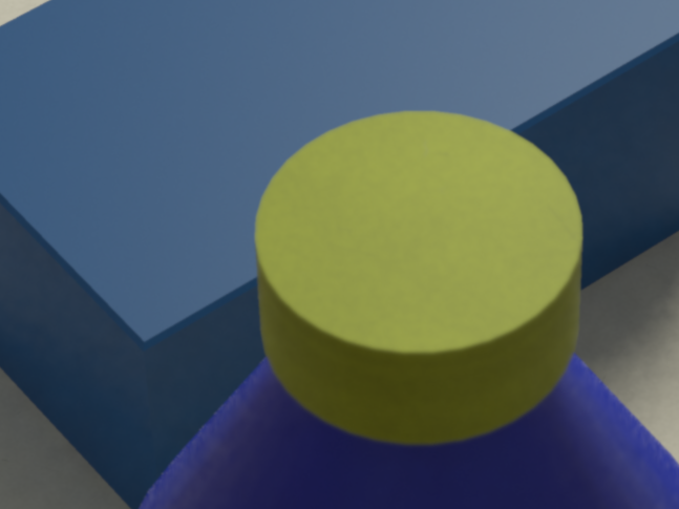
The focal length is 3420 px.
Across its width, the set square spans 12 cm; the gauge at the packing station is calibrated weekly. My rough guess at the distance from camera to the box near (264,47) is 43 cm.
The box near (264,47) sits 53 cm from the camera.
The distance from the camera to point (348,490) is 32 cm.
